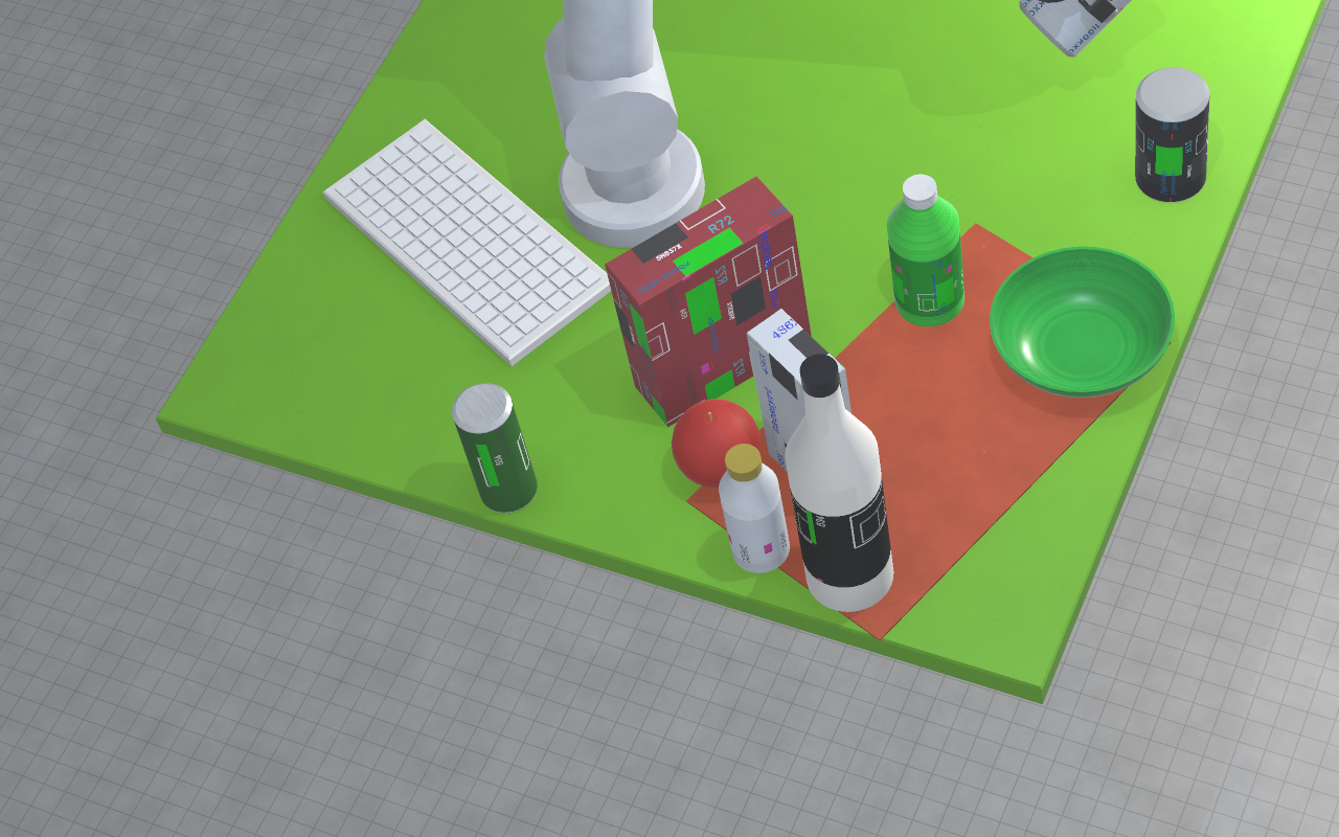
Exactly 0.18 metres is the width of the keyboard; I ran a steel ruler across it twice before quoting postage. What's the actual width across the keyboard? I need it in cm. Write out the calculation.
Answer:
Physical size = 18.0 cm (from the question)
Answer: 18.0 cm
